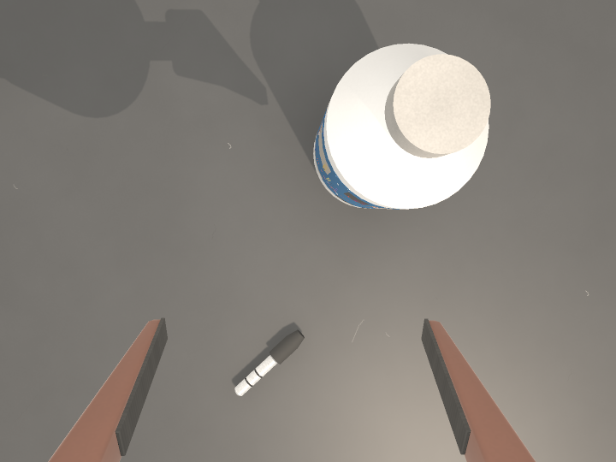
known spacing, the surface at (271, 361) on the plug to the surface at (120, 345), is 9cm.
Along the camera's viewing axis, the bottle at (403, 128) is 15cm out.
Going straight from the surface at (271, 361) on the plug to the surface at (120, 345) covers 9cm.
